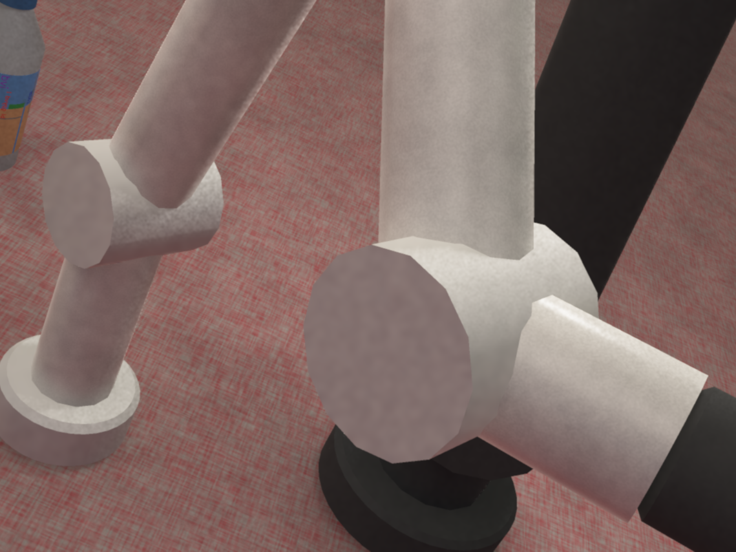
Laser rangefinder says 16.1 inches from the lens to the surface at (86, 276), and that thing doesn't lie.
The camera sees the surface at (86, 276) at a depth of 16.1 inches.
